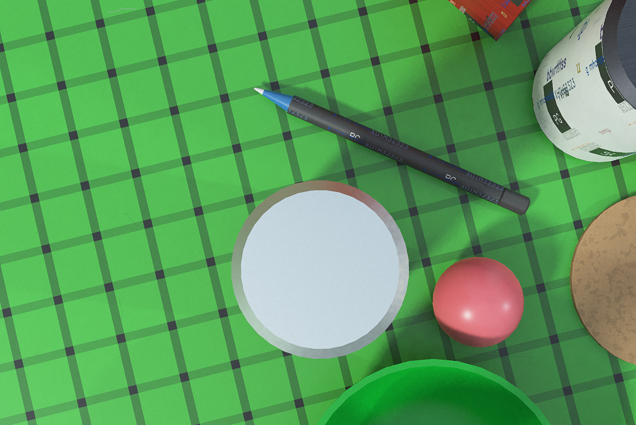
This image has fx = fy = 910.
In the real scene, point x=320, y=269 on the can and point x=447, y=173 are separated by 13.7 cm, point to point.
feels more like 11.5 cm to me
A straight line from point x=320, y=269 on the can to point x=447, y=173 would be 13.7 cm long.
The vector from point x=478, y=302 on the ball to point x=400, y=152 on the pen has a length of 8.5 cm.
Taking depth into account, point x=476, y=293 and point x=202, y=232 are 13.9 cm apart.
